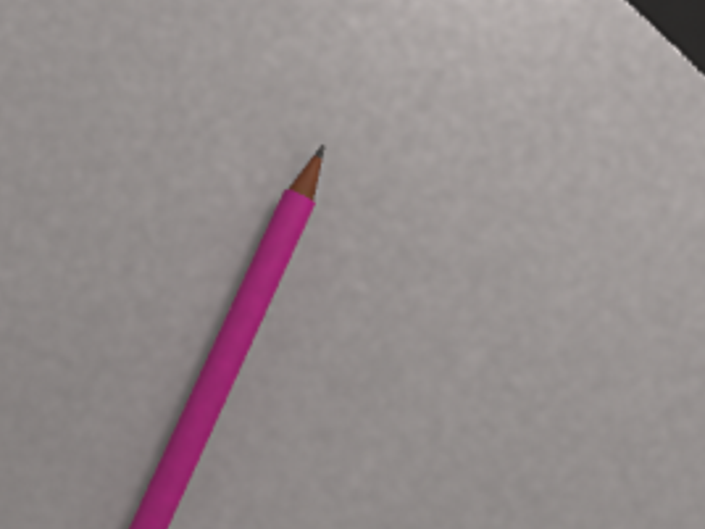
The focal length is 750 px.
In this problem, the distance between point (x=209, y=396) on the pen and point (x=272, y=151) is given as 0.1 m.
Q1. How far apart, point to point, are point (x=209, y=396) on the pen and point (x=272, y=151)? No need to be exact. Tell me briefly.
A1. Based on your figure, 0.1 m.

